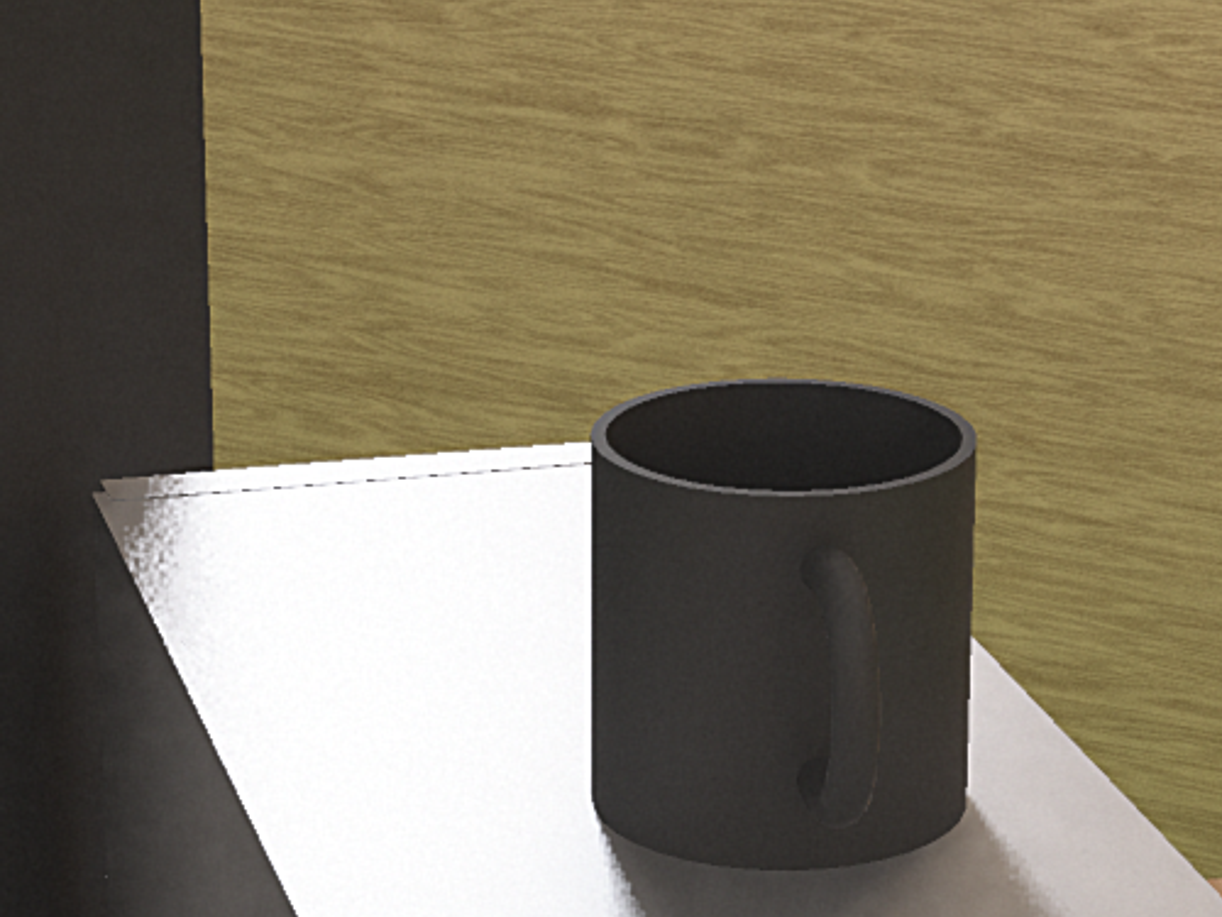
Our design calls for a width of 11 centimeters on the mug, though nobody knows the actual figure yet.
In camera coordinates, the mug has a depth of 95 centimeters.
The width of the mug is 8 centimeters.
